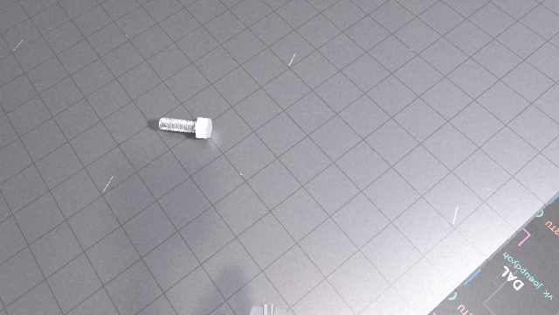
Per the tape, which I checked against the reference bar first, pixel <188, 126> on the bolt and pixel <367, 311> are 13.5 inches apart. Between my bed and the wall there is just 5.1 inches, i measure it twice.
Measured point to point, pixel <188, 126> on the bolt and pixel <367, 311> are 13.5 inches apart.
